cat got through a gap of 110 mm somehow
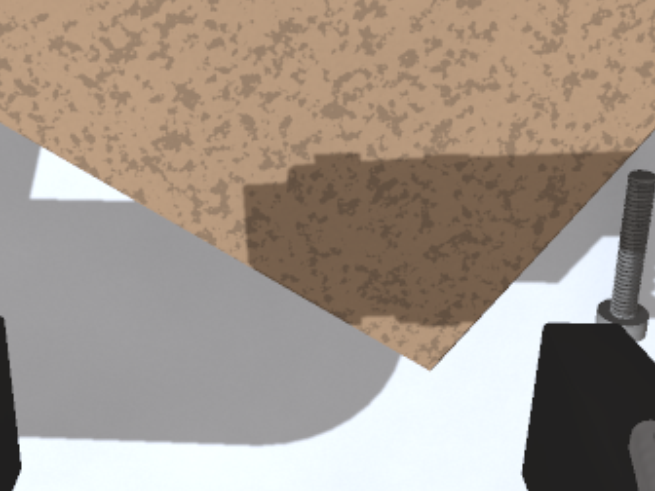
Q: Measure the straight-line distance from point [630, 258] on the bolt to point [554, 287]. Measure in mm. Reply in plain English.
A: Point [630, 258] on the bolt and point [554, 287] are 16 mm apart.
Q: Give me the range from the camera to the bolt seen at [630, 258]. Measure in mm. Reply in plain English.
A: Along the camera's viewing axis, the bolt seen at [630, 258] is 171 mm out.
